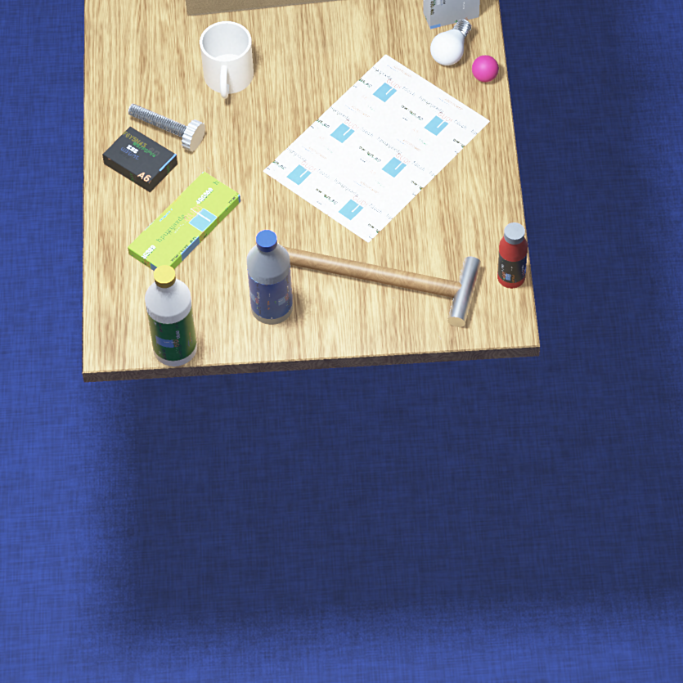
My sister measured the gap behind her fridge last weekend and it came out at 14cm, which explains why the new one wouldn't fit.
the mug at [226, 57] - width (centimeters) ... 8
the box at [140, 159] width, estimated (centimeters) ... 10
